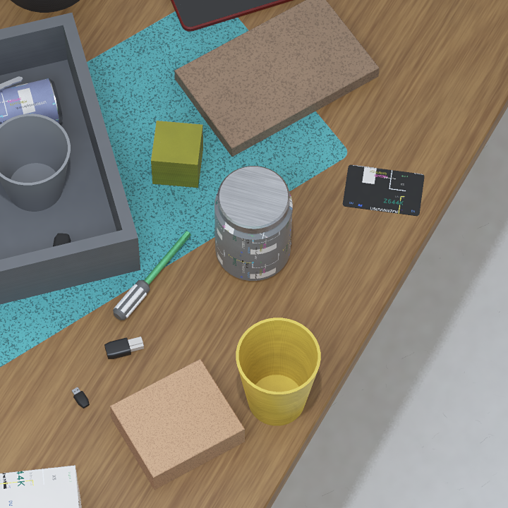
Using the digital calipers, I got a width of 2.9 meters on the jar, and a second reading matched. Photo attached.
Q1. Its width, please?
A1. I think there's been a mix-up: it looks like 0.08 meters, not 2.9 meters.

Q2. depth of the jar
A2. Maybe 2.41 meters.

